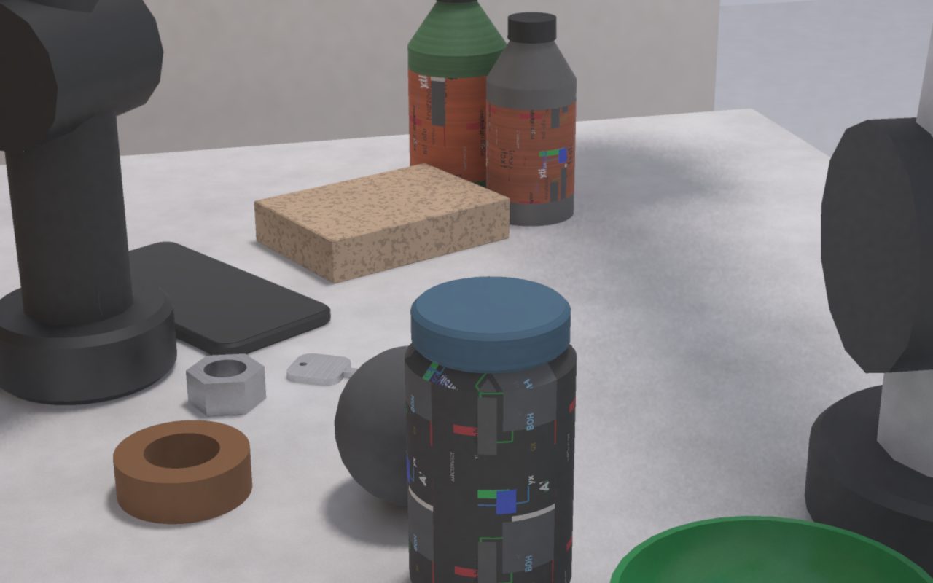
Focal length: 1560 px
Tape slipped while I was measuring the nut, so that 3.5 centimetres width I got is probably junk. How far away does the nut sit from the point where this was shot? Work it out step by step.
True size ~ 3.6 cm
Edge pixels: (187, 387), (264, 382)
Size in pixels = sqrt((264 - 187)**2 + (387 - 382)**2) = 77 px
Depth = focal length * true size / size in pixels = 1560 * 3.6 / 77 = 72.9 cm
